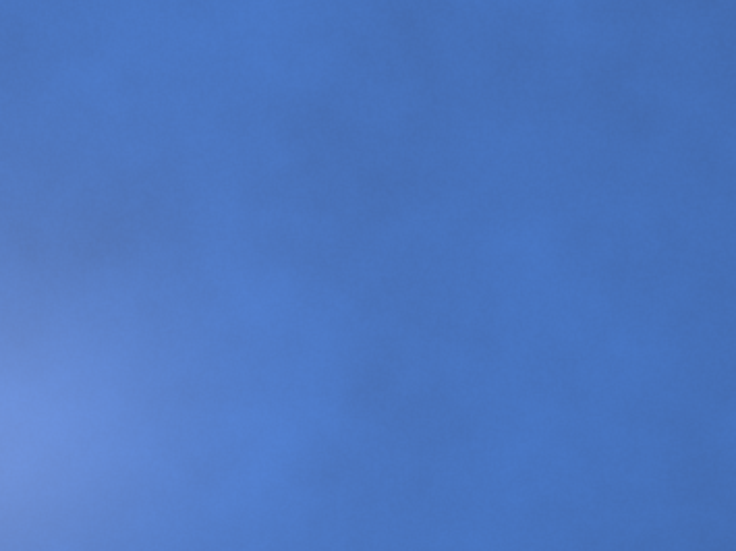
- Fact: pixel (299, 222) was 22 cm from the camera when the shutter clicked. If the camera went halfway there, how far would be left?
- 11 cm
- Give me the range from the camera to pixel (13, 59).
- 22 cm
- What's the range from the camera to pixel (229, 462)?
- 23 cm
